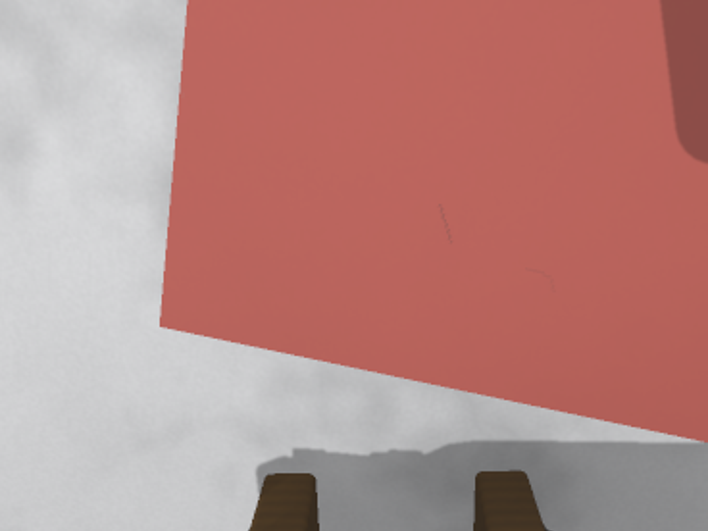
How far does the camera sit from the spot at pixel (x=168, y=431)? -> 11.2 cm.
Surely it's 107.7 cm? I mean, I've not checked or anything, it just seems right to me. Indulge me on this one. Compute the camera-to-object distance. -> Approximately 11.2 cm.
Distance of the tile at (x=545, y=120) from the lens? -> It's about 8.9 cm away.
